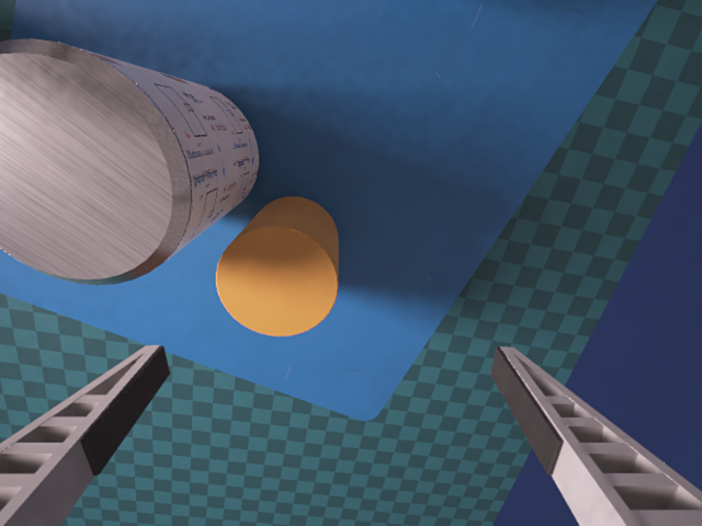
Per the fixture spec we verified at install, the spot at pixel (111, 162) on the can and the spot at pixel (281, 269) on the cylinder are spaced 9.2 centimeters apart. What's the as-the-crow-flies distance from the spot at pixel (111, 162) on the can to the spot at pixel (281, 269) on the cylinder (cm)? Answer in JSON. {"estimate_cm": 9.2}
